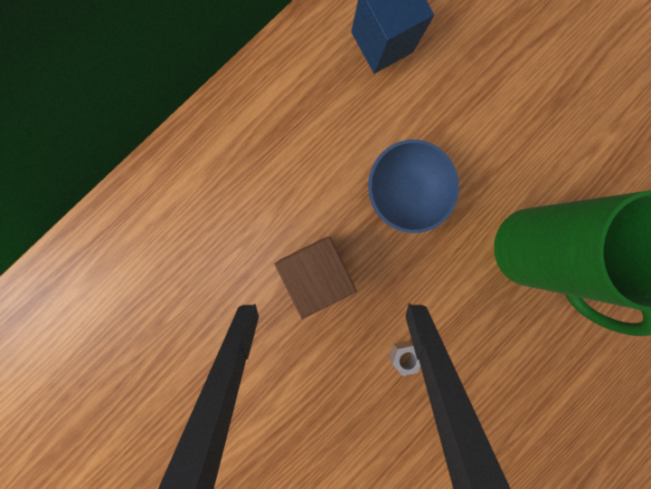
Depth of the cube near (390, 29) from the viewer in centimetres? 21.5 centimetres.
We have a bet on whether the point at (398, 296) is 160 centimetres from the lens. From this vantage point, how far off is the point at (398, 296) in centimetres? 26.4 centimetres.
